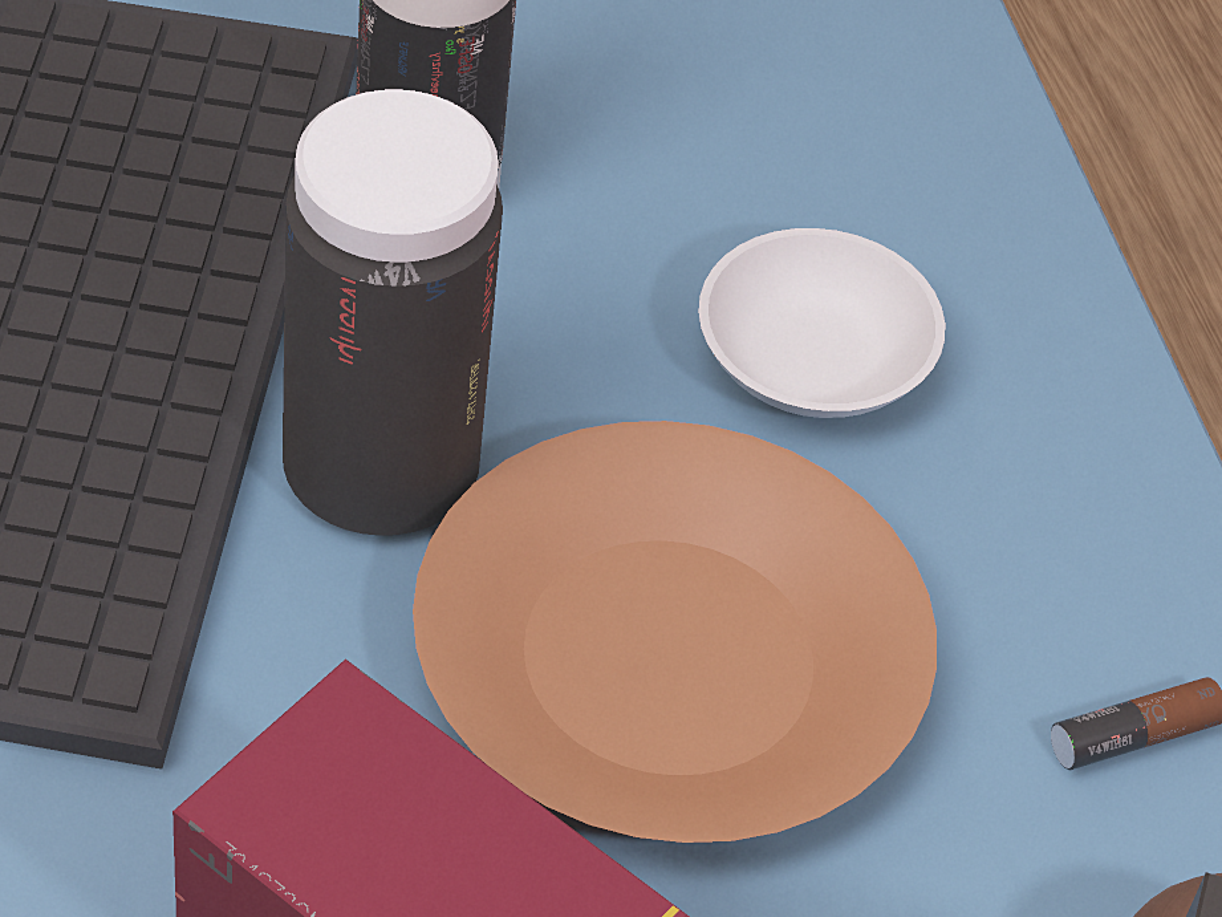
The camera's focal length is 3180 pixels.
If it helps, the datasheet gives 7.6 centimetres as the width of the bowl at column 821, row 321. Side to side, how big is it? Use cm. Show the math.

Physical size ≈ 7.6 cm (given)
No estimate is needed, so the answer is 7.6 cm.
